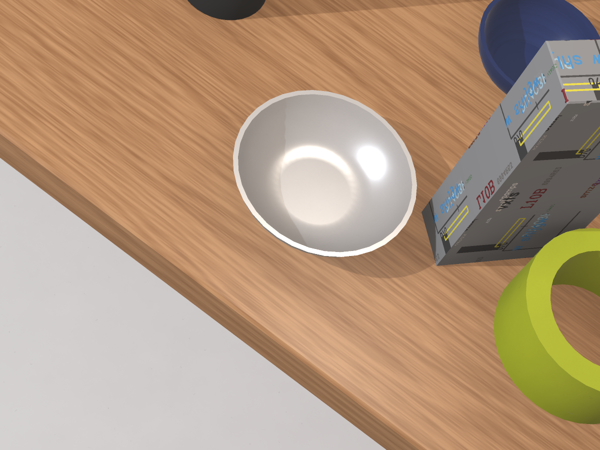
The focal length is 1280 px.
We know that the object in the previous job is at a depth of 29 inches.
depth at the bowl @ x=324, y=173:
31 inches.
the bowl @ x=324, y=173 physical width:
4.4 inches.
